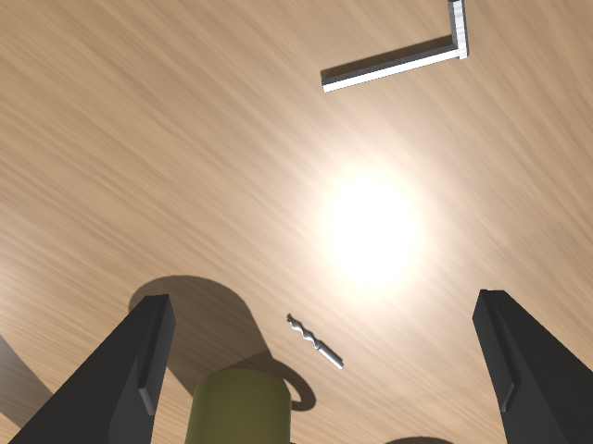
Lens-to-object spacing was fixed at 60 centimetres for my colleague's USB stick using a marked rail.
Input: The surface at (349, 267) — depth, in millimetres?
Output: 279 mm
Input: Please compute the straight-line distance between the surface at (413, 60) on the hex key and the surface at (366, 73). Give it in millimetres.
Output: 18 mm
